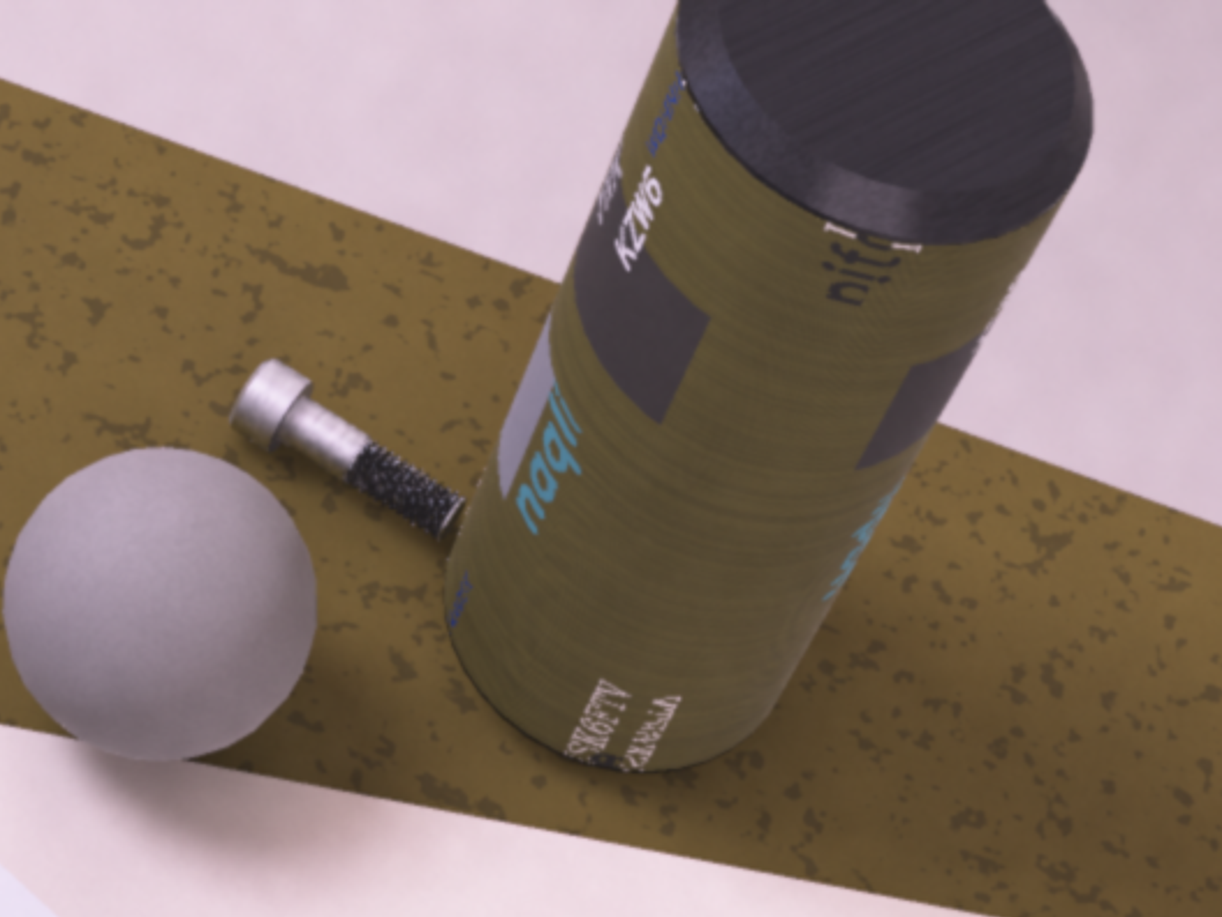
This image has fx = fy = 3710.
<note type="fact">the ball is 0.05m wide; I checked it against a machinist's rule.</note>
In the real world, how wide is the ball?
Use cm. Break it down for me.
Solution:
Real span ≈ 5.0 cm (as stated)
There's nothing to calculate: the width is 5.0 cm.
